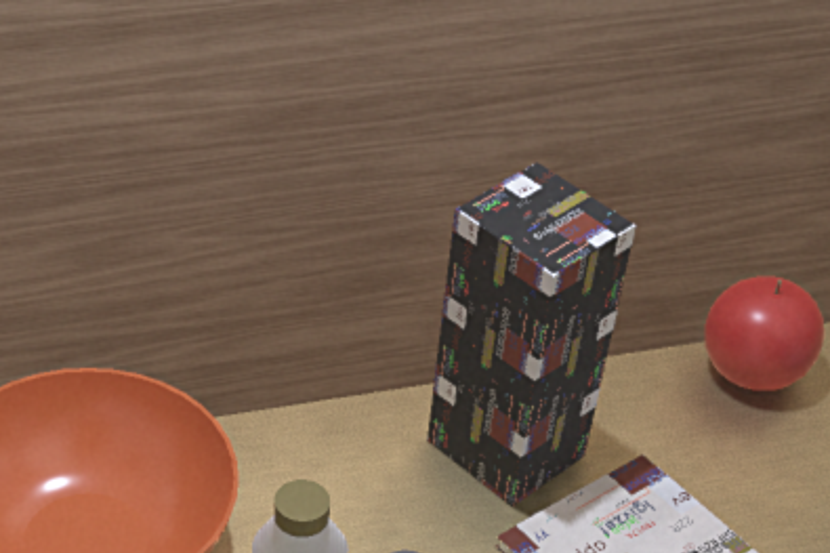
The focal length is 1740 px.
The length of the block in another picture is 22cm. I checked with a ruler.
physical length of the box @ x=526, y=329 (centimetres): 20.6
